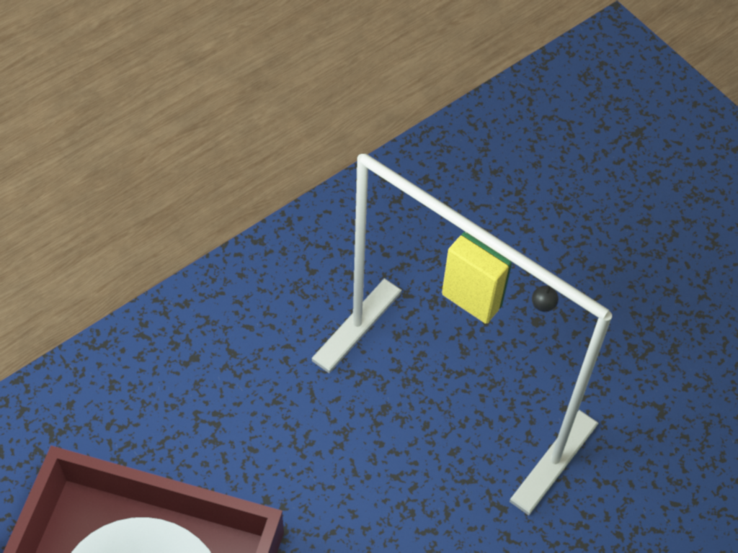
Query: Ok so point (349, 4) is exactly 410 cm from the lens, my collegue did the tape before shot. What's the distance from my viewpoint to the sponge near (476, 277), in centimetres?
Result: Around 201 cm.
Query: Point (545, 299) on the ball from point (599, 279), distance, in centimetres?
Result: Around 62 cm.
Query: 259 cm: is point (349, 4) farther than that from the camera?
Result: Yes.
